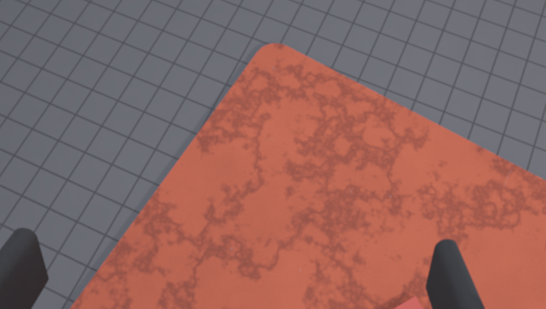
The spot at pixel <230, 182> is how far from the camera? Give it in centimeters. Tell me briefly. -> 24.4 cm from the camera.
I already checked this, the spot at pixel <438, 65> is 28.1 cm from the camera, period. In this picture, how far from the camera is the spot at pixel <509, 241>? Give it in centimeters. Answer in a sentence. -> It's 24.3 cm away.
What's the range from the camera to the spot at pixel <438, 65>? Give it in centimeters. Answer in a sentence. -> The camera is 28.1 cm from the spot at pixel <438, 65>.
